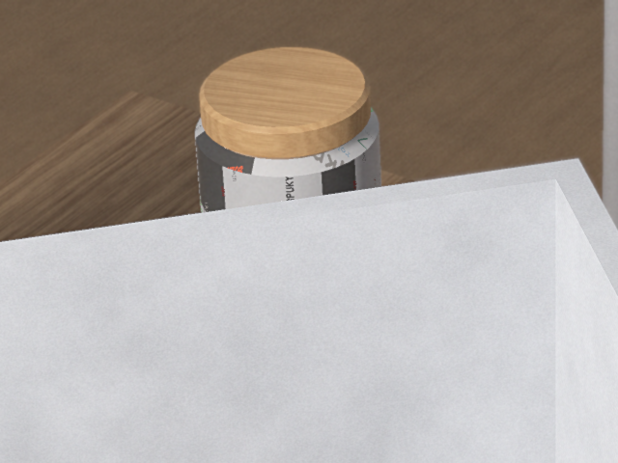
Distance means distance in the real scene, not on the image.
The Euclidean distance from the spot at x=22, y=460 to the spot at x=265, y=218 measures 11.8 centimeters.
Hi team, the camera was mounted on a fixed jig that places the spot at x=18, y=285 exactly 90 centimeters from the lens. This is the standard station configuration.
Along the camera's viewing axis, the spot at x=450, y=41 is 318.2 centimeters out.
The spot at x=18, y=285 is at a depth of 90 centimeters.
